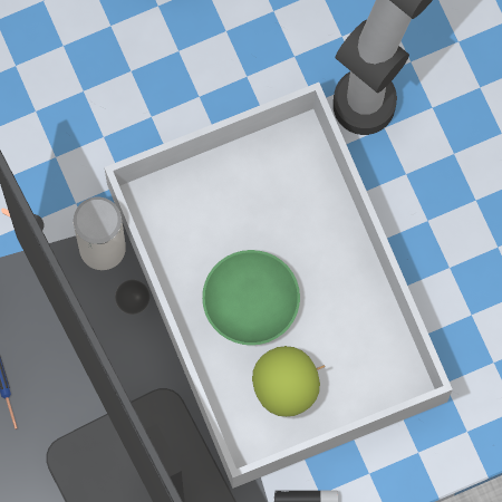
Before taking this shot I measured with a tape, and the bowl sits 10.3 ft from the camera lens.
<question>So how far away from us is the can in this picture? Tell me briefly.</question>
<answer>9.9 ft from the camera.</answer>
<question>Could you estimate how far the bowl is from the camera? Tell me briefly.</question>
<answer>From what you told me, 10.3 ft.</answer>
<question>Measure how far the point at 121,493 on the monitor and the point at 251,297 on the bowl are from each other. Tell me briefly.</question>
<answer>0.9 ft</answer>
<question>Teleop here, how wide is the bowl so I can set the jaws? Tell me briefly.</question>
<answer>0.4 ft</answer>
